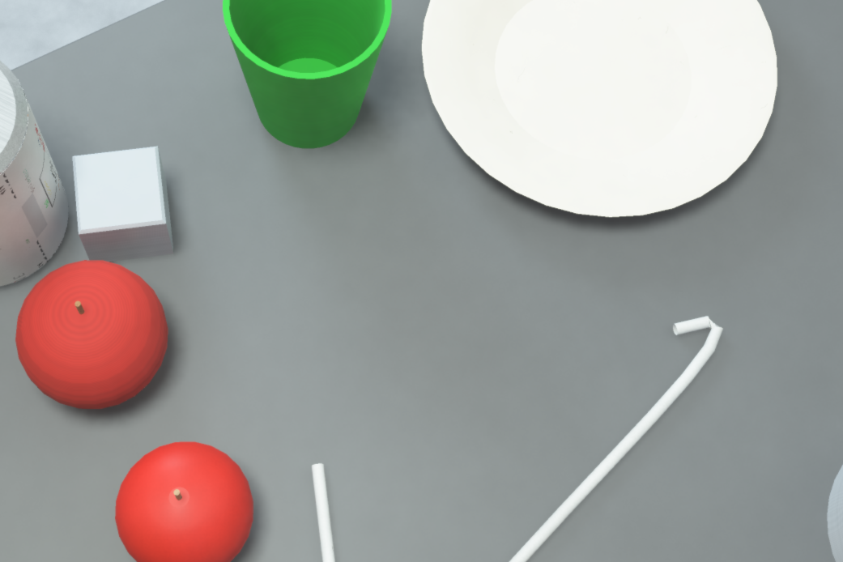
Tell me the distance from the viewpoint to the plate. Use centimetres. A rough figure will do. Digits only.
70
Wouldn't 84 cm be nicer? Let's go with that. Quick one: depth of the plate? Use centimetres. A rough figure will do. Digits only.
70
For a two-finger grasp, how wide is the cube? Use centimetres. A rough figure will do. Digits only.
4
